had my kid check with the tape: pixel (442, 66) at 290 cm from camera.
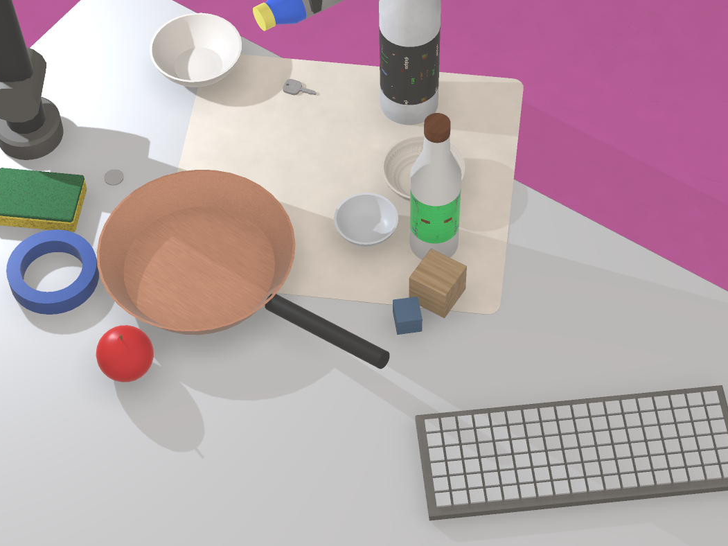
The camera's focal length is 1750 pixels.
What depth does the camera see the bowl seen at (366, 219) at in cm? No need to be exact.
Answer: 192 cm
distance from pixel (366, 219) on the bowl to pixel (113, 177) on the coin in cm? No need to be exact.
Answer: 29 cm
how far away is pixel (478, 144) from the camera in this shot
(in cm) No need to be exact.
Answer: 198 cm
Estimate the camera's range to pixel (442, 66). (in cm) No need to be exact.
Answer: 290 cm
